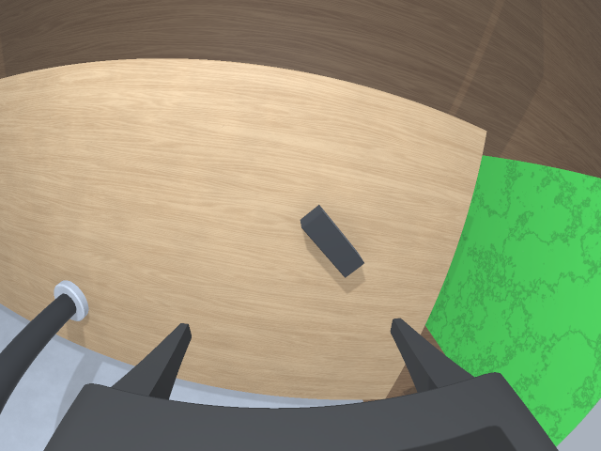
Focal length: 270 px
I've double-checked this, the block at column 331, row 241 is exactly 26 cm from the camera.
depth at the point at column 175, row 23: 57 cm
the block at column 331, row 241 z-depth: 26 cm
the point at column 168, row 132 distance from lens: 25 cm
